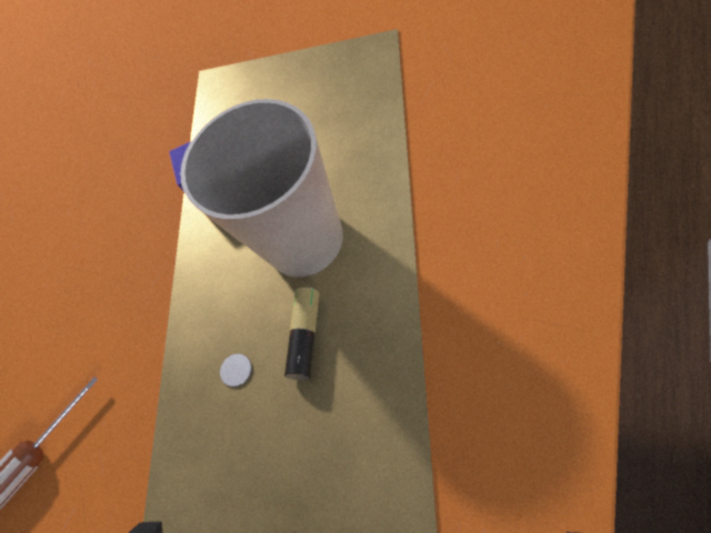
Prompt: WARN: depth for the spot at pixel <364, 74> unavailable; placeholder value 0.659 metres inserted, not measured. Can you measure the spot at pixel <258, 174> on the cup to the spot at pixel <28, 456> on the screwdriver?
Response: 0.266 metres.

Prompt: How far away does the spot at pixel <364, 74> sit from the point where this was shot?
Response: 0.536 metres.

